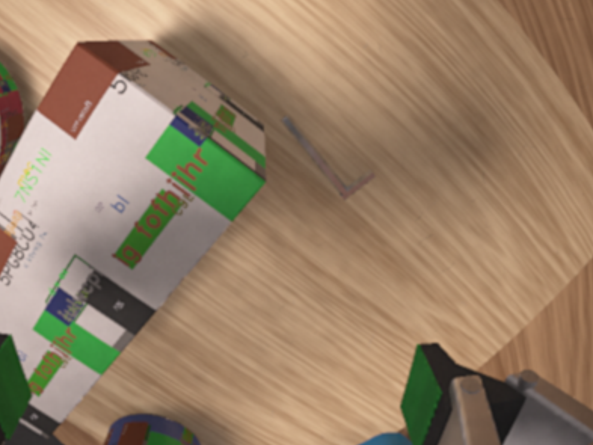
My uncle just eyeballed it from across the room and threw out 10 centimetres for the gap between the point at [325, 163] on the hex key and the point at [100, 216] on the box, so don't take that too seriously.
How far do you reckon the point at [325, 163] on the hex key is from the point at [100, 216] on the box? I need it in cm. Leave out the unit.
12.6
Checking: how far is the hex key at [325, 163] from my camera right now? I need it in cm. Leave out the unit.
23
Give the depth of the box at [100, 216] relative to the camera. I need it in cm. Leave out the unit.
13.4
